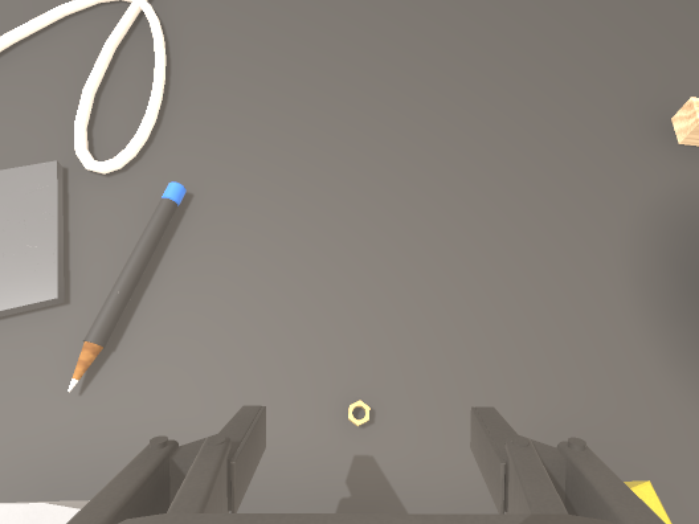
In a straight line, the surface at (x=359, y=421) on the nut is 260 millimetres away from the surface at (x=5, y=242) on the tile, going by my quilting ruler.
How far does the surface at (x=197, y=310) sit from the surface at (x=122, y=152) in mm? It comes to 140 millimetres.
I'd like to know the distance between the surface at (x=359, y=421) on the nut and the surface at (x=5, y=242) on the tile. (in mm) That's given as 260 millimetres.
